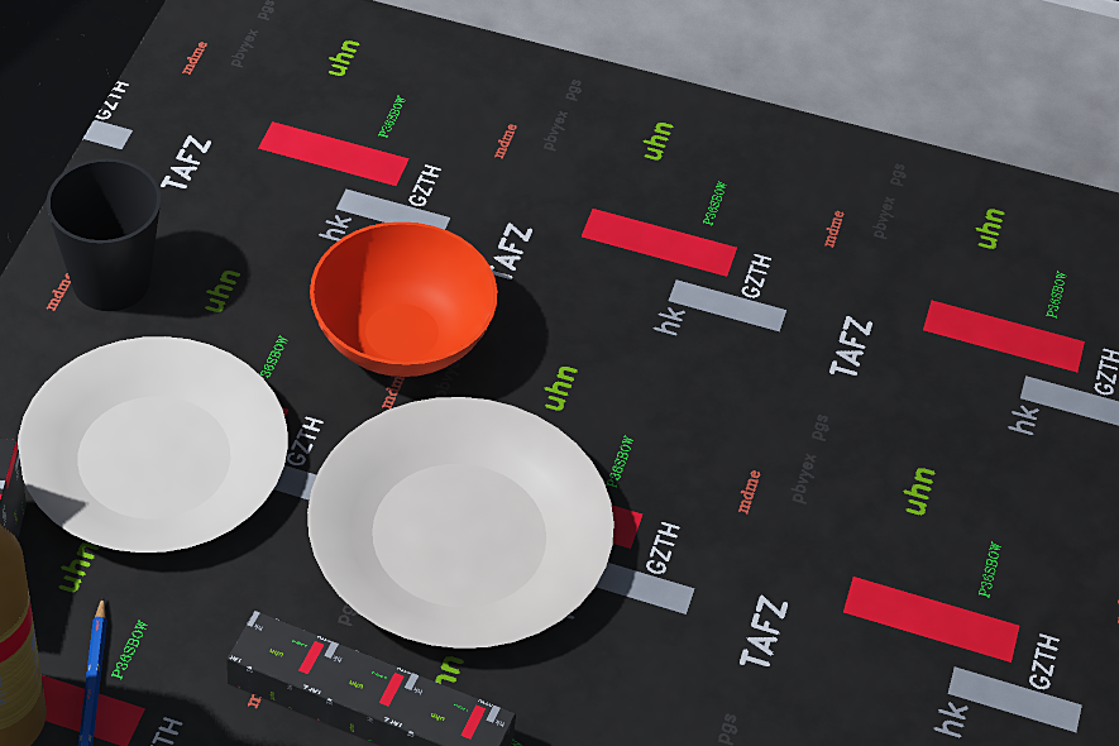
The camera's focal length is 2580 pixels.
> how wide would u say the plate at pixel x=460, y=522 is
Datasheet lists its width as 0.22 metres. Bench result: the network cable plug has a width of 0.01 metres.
0.22 metres
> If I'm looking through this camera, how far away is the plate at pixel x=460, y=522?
1.89 metres
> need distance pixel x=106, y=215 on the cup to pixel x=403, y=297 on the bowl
0.24 metres
